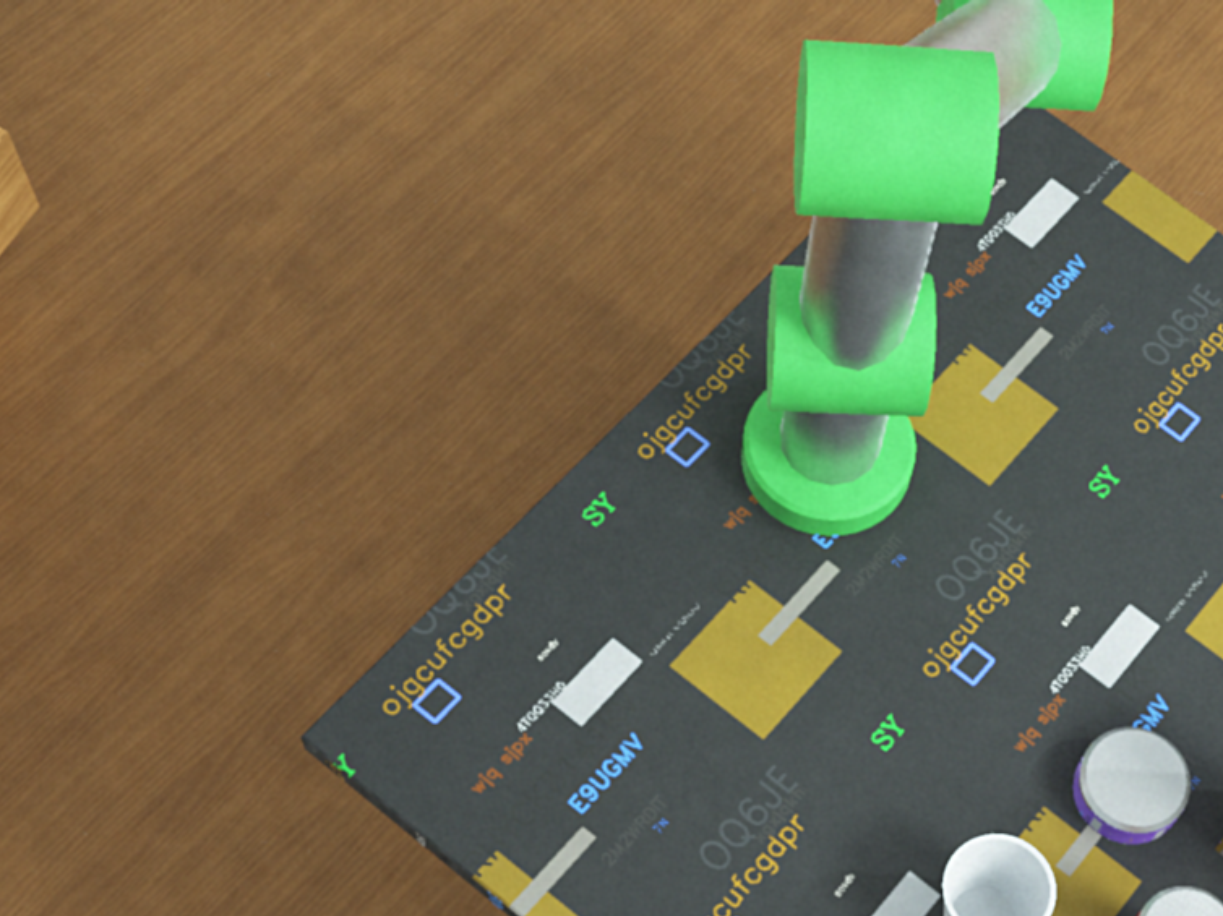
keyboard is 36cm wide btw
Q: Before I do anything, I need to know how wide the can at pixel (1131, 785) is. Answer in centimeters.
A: ~8cm
